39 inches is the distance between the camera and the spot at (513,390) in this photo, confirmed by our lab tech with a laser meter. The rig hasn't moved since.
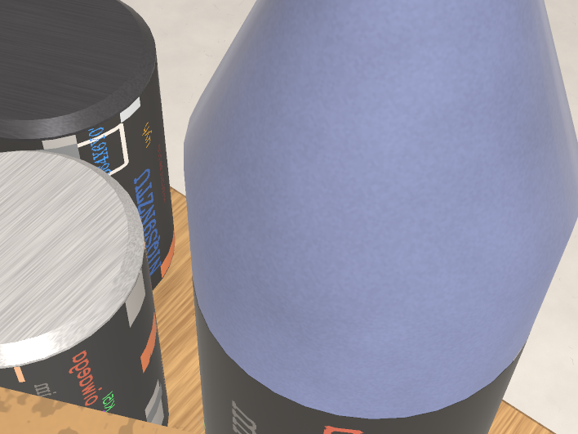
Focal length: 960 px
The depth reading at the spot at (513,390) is 39 inches.
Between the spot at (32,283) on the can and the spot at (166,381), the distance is 4.4 inches.
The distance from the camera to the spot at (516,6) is 5.2 inches.
